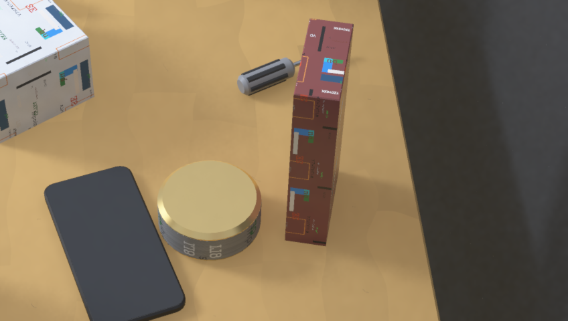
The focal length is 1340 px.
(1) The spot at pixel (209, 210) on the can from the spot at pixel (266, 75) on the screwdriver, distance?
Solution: 180 millimeters
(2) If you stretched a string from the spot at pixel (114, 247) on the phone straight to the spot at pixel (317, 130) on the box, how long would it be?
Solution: 206 millimeters
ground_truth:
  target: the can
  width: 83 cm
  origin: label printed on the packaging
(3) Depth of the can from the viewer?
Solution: 1081 millimeters
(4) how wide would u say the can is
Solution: 83 cm can't be right. It looks like about 83 millimeters.
